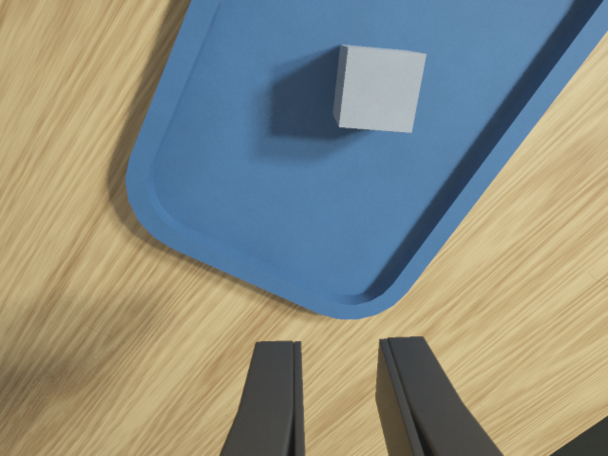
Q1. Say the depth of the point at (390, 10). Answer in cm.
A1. Depth: 14 centimeters.

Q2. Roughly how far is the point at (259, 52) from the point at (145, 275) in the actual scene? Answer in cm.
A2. Around 11 centimeters.

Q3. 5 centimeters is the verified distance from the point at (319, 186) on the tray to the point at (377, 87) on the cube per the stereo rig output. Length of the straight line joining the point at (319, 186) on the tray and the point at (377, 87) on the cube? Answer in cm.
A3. I get 5 centimeters.

